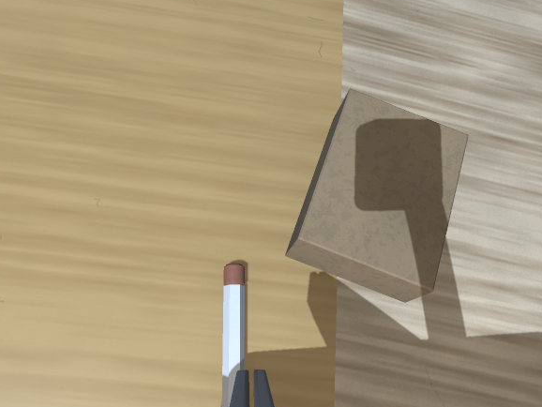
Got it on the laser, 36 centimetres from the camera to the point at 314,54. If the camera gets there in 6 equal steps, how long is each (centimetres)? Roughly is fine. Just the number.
6
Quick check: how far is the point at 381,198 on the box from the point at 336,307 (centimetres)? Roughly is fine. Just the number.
7
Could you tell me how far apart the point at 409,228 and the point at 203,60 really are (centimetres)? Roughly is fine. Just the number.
18
